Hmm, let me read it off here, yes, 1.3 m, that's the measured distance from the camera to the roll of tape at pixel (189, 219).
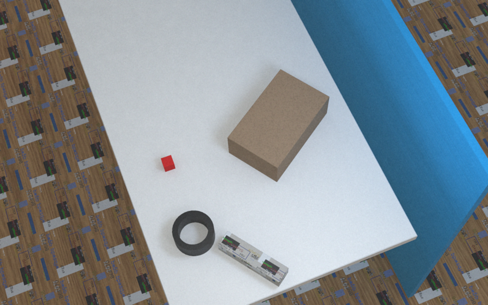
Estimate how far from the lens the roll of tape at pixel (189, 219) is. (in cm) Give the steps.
Distance = 130.0 cm (given)
No estimate is needed, so the answer is 130.0 cm.
